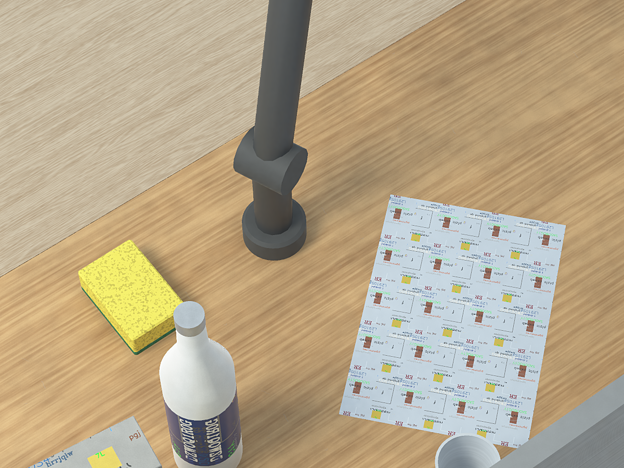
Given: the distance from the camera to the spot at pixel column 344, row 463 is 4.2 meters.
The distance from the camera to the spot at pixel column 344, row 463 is 4.2 meters.
